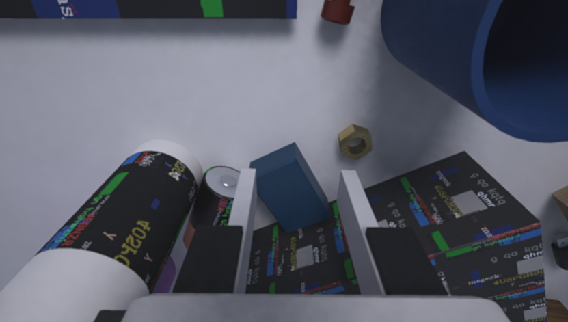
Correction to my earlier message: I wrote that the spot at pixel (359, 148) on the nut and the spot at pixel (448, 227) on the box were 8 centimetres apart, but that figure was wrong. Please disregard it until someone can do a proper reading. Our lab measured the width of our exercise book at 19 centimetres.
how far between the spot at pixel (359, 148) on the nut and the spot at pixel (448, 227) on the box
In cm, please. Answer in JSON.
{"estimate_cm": 7}
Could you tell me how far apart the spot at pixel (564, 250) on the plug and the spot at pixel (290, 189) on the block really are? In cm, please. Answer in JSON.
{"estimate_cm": 23}
